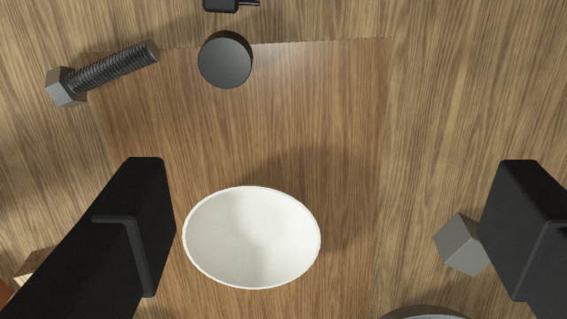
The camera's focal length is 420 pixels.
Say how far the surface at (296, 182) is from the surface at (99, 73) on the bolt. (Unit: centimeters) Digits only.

21

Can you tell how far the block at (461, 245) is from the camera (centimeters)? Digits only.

42.6

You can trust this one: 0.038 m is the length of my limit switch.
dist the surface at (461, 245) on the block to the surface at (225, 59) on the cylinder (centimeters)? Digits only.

29.7

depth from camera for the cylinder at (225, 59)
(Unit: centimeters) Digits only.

34.2

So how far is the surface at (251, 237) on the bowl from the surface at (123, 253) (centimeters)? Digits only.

38.8

